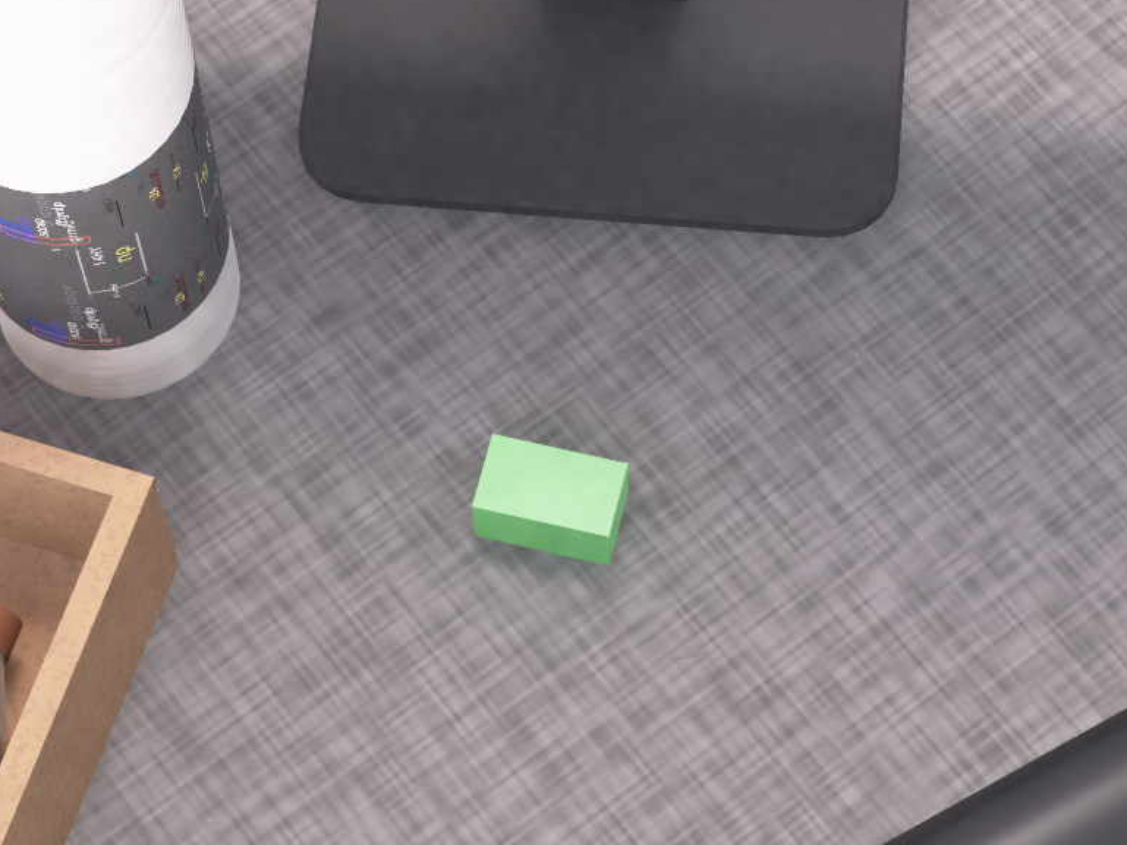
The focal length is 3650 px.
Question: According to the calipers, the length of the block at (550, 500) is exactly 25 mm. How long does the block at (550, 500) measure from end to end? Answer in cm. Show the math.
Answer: Real size = 2.5 cm (as stated)
There's nothing to calculate: the length is 2.5 cm.
